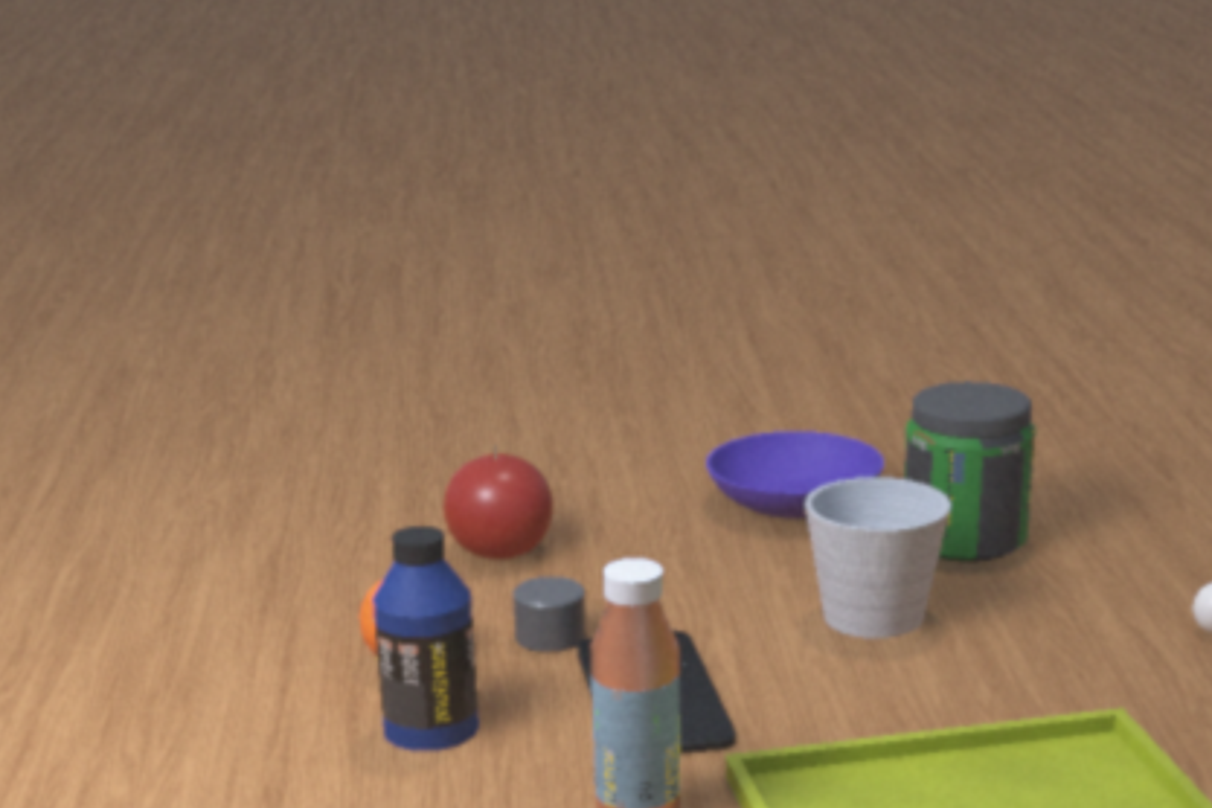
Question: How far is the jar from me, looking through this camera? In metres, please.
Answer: 1.392

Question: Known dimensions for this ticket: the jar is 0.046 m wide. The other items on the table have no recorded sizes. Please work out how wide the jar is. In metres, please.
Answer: 0.046

